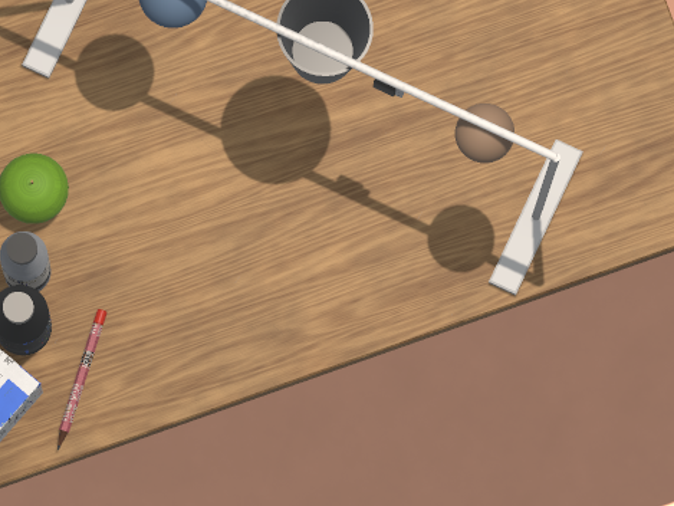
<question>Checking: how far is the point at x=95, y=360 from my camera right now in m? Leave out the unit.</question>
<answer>5.54</answer>
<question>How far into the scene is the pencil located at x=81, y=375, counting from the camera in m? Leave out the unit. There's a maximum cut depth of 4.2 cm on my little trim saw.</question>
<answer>5.53</answer>
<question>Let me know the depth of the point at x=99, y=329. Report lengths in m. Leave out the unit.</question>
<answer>5.54</answer>
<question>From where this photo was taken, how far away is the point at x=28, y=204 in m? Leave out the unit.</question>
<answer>5.51</answer>
